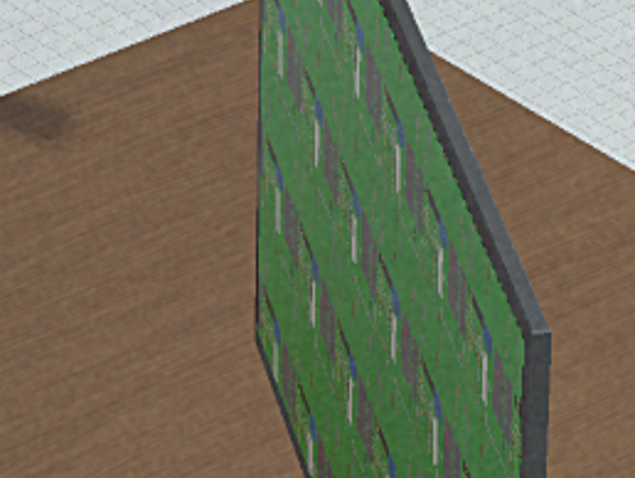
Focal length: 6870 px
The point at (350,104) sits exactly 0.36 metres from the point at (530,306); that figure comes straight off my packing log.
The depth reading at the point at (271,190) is 3.51 metres.
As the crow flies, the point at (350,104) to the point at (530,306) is 0.36 metres.
